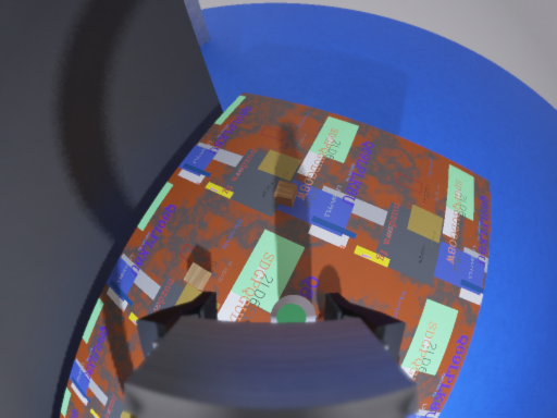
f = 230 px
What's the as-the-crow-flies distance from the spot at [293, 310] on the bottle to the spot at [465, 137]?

195.9 centimetres

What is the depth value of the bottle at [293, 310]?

21.1 centimetres

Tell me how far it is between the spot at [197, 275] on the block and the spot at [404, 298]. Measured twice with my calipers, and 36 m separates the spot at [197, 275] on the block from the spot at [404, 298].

It looks closer to 35.9 centimetres, so I'd double-check that 36 m.

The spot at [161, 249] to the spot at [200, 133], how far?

43.7 centimetres

